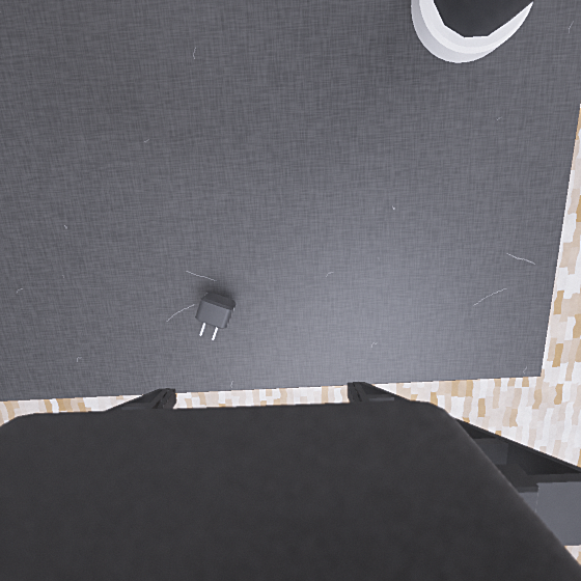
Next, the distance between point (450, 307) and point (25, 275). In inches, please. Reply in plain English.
approx 16.9 inches
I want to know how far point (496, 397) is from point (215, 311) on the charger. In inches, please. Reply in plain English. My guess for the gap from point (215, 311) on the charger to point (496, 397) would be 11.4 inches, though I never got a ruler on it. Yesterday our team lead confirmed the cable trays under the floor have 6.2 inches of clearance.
The distance is about 43.4 inches.
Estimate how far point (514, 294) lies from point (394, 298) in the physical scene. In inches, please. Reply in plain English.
Around 4.7 inches.
